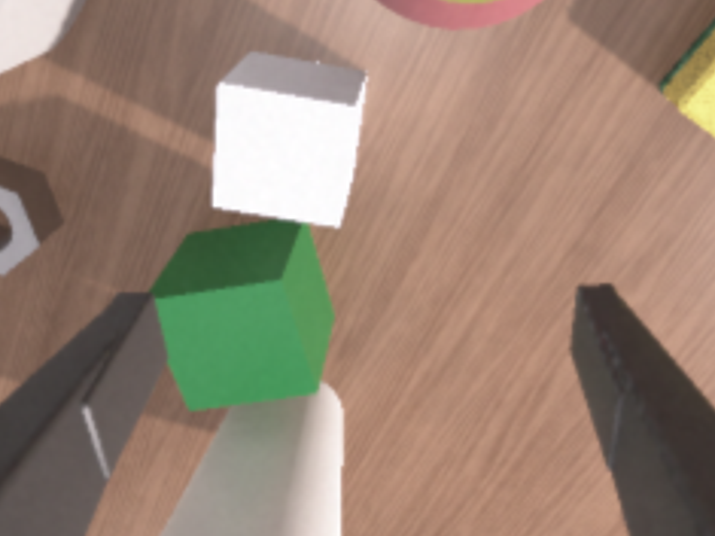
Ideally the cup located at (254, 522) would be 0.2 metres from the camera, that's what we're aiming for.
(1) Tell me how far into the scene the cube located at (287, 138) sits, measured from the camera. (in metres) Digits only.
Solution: 0.218
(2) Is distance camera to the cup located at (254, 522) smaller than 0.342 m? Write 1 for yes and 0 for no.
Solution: 1
